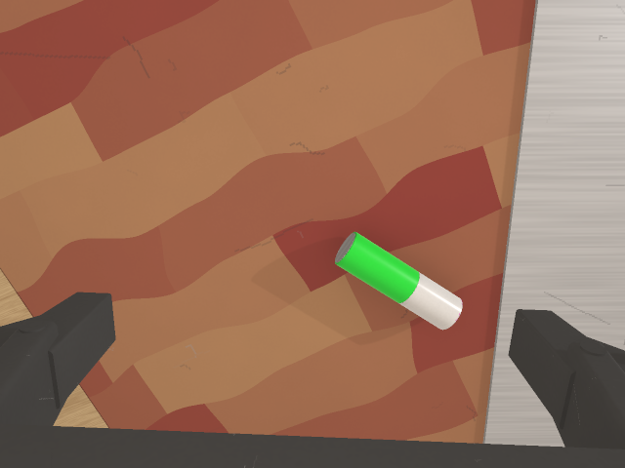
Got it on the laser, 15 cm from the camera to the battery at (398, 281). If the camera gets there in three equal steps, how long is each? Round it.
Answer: 5 cm.
